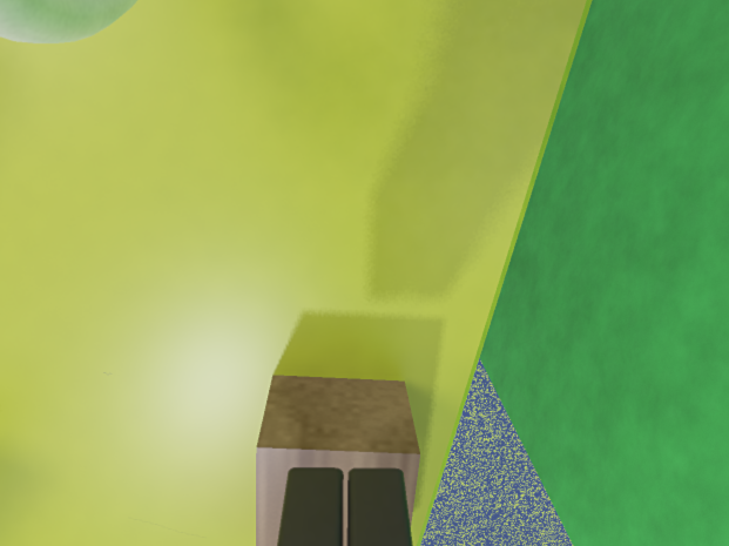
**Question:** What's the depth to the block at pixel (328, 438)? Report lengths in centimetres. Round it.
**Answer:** 12 cm

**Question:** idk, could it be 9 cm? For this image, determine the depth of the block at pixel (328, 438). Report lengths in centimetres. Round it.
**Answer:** 12 cm

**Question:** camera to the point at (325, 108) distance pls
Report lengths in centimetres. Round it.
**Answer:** 13 cm

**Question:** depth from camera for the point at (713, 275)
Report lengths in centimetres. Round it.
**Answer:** 53 cm

